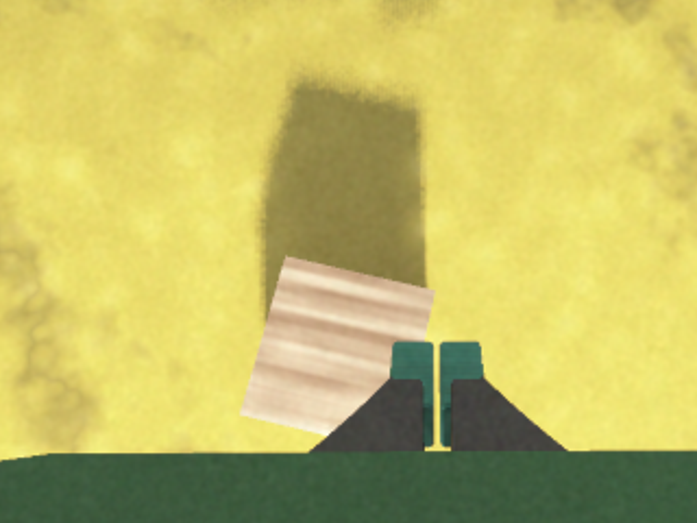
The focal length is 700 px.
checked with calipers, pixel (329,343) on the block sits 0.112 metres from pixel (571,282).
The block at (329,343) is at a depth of 0.235 metres.
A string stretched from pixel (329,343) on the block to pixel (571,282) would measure 0.112 metres.
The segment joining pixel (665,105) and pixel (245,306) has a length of 0.204 metres.
